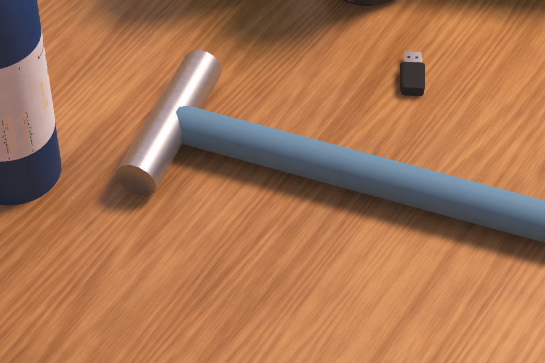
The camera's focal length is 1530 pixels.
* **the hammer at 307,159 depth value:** 37 in.
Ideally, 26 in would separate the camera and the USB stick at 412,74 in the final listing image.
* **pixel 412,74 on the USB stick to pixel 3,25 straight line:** 12 in.
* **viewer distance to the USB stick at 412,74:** 40 in.
